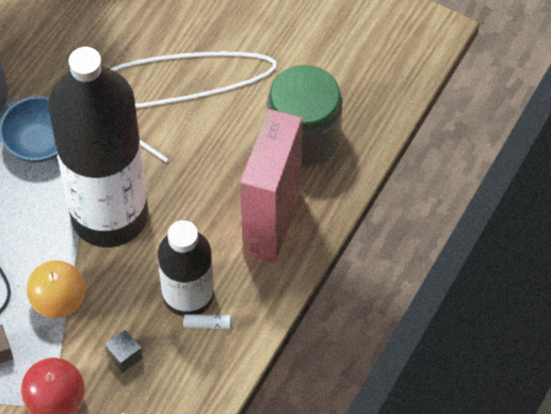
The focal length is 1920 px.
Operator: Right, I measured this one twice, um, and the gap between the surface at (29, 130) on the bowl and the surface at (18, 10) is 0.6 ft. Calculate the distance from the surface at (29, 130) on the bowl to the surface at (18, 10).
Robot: 0.6 ft
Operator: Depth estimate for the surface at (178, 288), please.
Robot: 7.1 ft
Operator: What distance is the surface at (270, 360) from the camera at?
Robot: 7.2 ft
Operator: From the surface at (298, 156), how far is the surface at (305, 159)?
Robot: 0.3 ft
